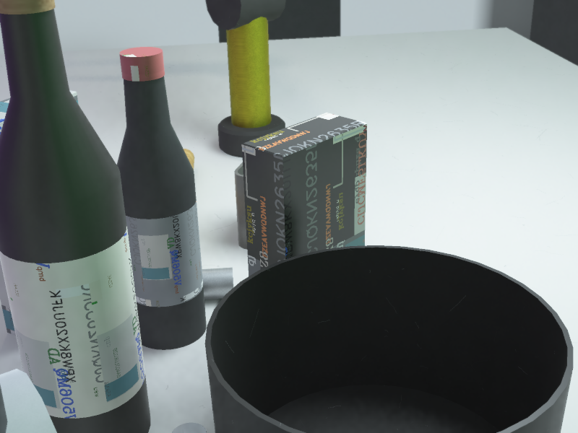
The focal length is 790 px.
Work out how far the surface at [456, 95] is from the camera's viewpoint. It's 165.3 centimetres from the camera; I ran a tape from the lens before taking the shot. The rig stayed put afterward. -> 165.3 centimetres
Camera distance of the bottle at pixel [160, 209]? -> 77.1 centimetres
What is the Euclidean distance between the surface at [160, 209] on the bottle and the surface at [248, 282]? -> 15.6 centimetres
